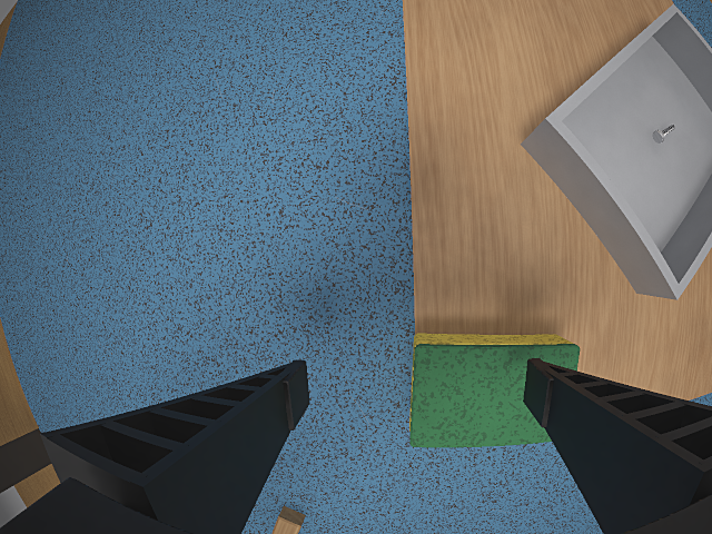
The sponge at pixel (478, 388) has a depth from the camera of 15.9 centimeters.
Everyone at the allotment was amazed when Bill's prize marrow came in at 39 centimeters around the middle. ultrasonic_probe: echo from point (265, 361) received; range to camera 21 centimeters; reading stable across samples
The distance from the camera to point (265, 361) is 21 centimeters.
